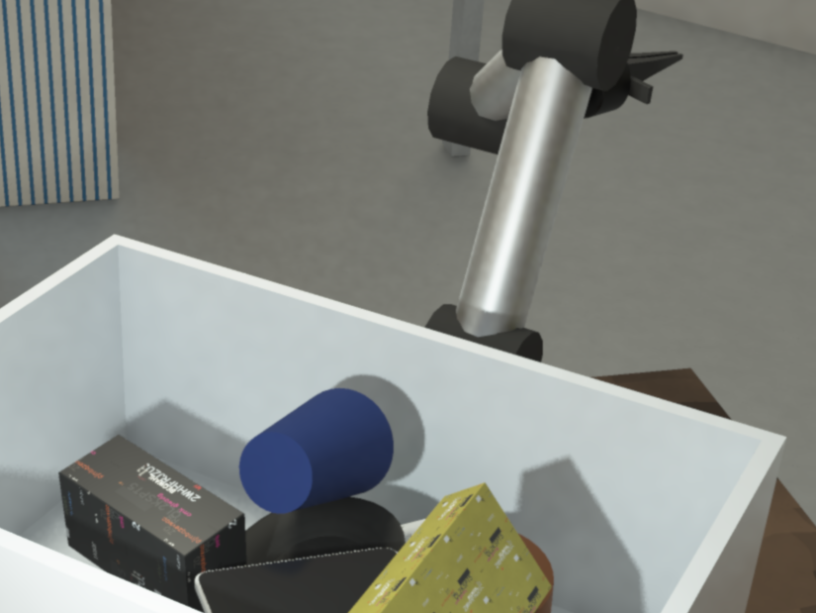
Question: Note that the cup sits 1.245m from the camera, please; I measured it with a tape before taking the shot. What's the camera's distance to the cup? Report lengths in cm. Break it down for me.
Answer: Depth = 124.5 cm (given)
There's nothing to calculate: the depth is 124.5 cm.
